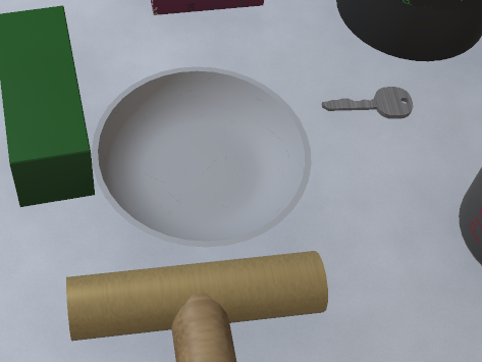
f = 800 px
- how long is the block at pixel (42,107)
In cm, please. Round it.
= 10
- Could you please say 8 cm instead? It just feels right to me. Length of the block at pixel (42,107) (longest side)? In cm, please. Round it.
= 10
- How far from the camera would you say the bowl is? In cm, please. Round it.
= 40
